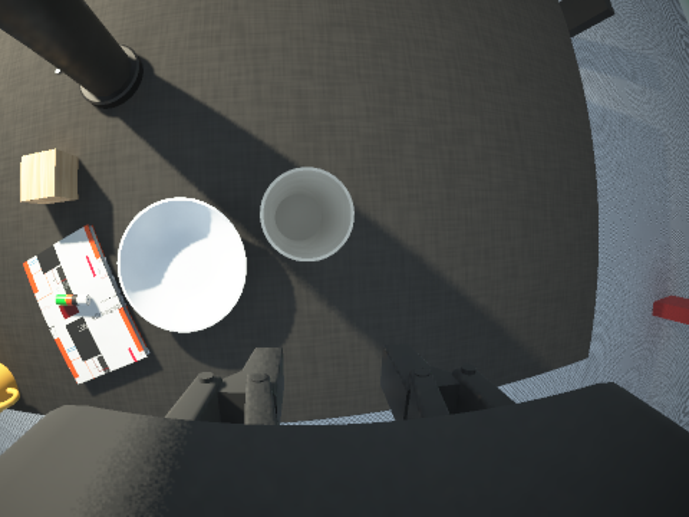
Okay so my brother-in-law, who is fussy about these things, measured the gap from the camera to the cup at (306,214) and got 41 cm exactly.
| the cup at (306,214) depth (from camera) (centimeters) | 41 |
